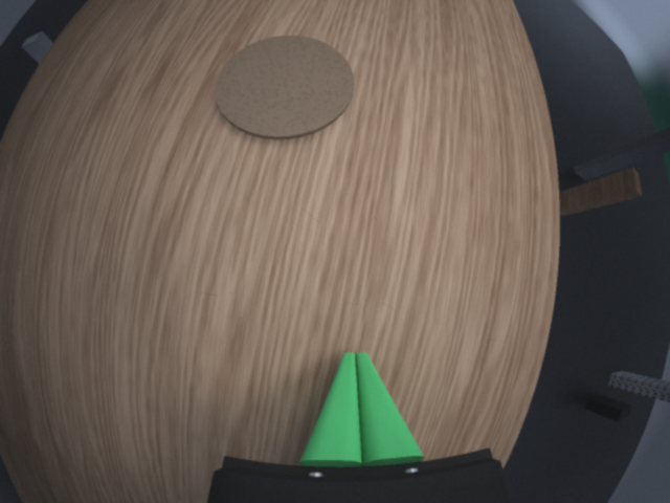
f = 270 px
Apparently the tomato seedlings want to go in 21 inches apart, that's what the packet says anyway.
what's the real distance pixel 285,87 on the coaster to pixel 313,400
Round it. 7 inches.
